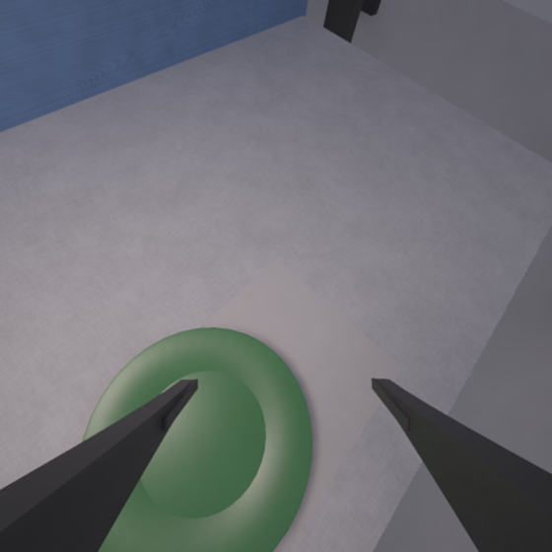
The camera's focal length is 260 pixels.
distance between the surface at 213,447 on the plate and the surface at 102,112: 26.1 inches.
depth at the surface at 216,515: 11.5 inches.
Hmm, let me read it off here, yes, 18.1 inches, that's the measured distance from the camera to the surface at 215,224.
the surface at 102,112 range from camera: 21.5 inches.
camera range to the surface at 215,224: 18.1 inches.
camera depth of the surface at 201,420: 13 inches.
